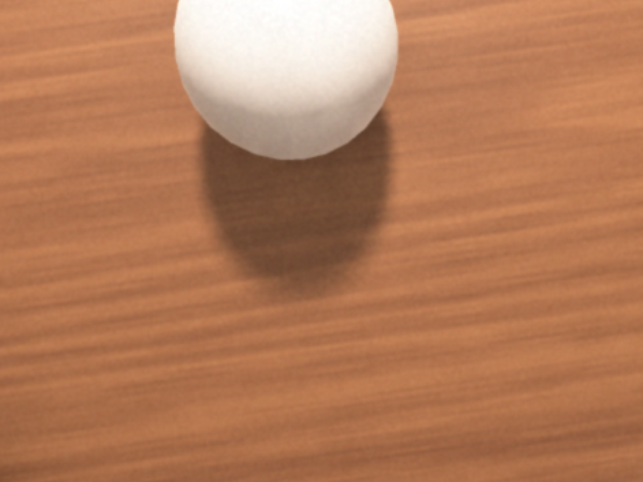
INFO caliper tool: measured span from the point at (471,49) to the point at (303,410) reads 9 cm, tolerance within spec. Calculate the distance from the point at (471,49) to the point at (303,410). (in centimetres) 9 cm
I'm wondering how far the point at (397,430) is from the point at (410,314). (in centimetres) 3 cm
